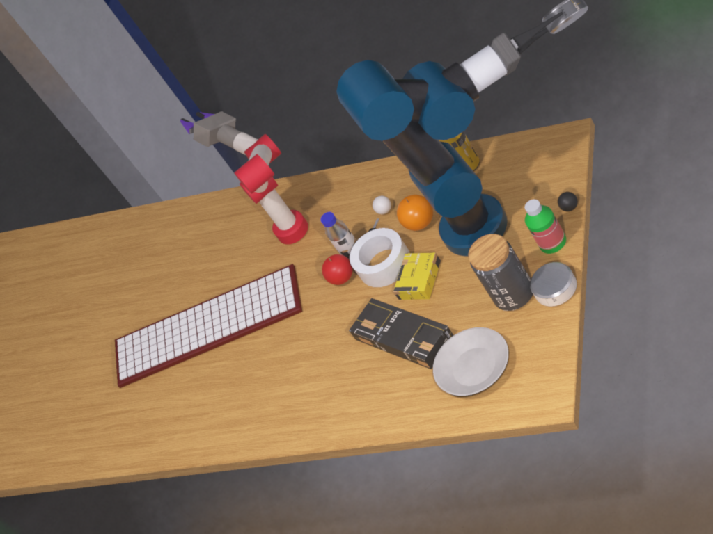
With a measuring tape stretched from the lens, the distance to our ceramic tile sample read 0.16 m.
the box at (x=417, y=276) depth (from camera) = 3.35 m.
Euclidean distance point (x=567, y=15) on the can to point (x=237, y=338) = 0.97 m.
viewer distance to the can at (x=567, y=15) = 3.11 m.
